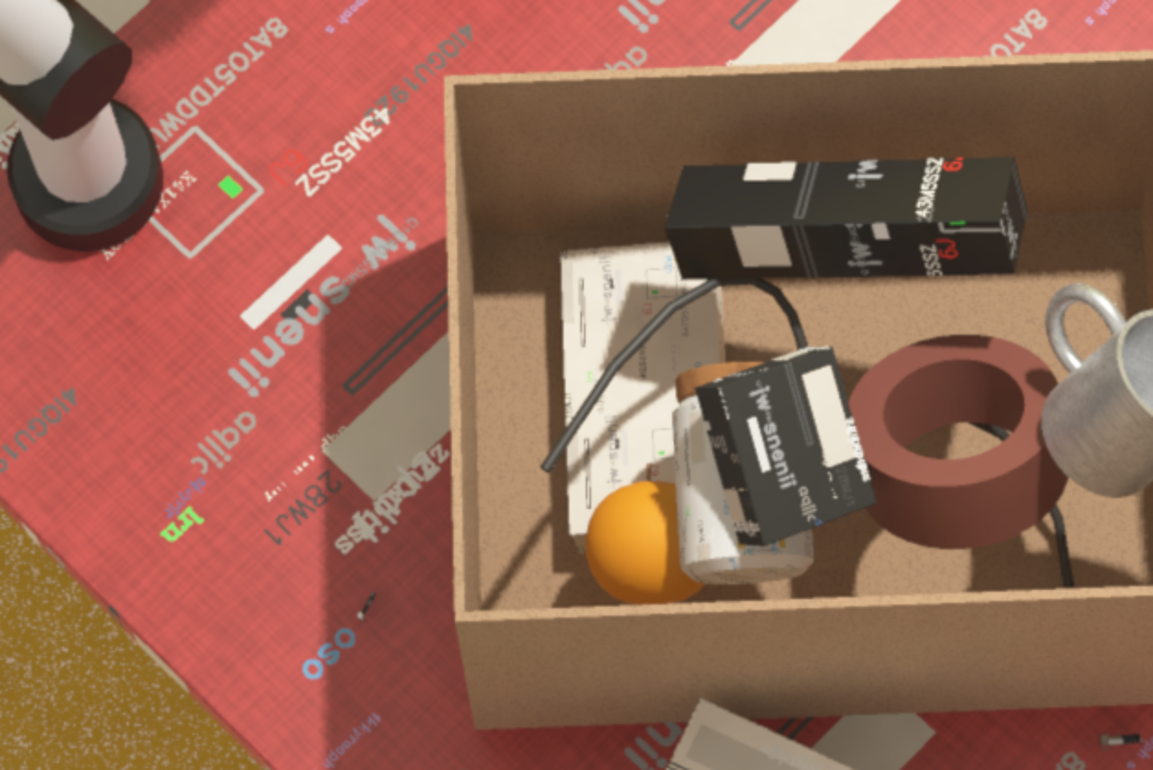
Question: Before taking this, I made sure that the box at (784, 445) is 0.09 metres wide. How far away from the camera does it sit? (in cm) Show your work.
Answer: Physical size = 9.0 cm (as stated)
Opposite edges: (716, 466), (854, 426)
Size in the image = √((854 - 716)² + (466 - 426)²) = 144 px
Focal length ≈ 3940 px
Depth = focal length · physical size / size in the image = 3940 · 9.0 / 144 = 246.2 cm
